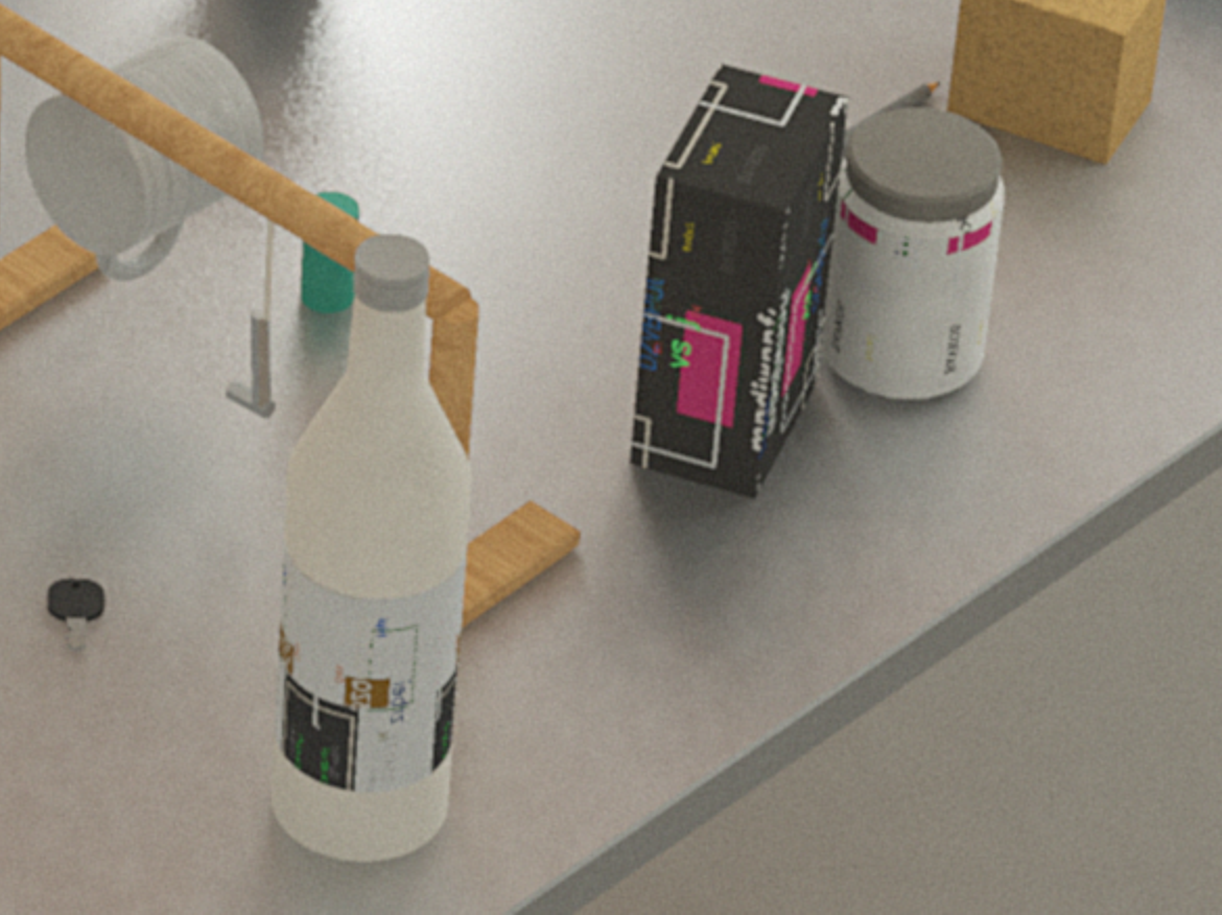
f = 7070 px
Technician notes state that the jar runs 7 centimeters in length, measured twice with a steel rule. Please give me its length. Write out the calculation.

Physical size ≈ 7.0 cm (from the question)
There's nothing to calculate: the length is 7.0 cm.
